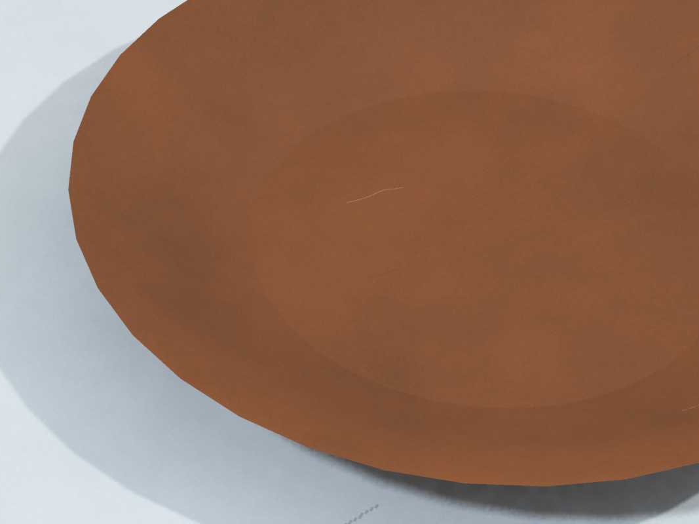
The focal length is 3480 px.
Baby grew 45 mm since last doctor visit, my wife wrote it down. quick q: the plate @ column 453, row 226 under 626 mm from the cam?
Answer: no
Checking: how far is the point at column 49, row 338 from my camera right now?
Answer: Approximately 854 mm.
